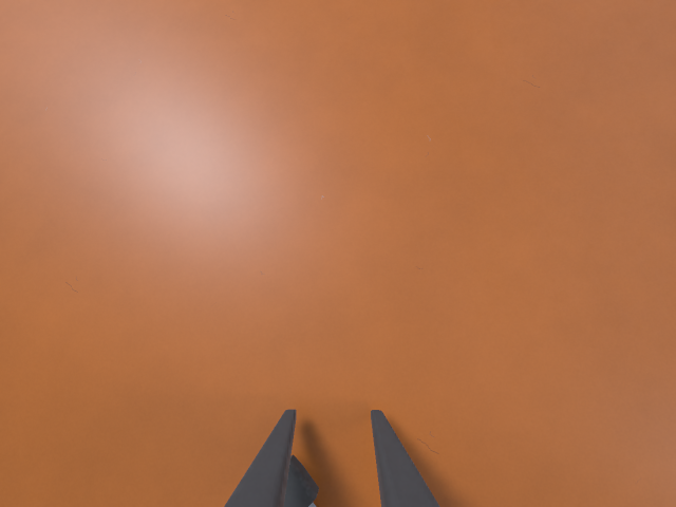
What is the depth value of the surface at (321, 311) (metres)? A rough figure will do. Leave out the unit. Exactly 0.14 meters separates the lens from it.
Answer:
0.14
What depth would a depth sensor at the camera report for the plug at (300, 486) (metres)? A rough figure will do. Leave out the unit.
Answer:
0.11
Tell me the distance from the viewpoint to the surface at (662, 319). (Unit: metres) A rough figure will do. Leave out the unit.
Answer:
0.13
